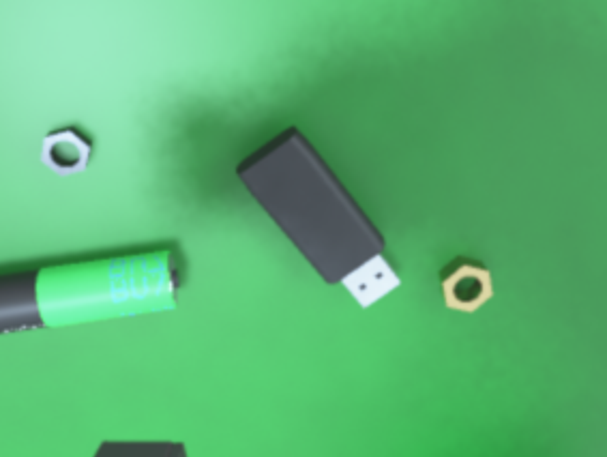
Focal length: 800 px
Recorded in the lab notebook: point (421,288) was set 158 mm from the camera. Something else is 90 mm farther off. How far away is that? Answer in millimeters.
248
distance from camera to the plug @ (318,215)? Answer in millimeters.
142
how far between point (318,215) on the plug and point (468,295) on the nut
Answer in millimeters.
37
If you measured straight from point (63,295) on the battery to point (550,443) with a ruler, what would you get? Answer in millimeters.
110
